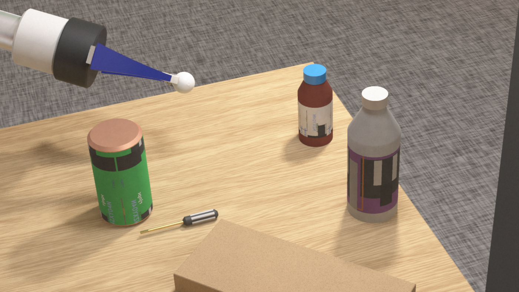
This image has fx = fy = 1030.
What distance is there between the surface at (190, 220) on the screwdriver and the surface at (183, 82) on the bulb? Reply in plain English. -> It's about 17.3cm.
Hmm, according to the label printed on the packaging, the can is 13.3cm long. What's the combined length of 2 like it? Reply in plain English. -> It works out to 26.6cm.
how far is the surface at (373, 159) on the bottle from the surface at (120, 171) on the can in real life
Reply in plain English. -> Straight line: 29.7cm.
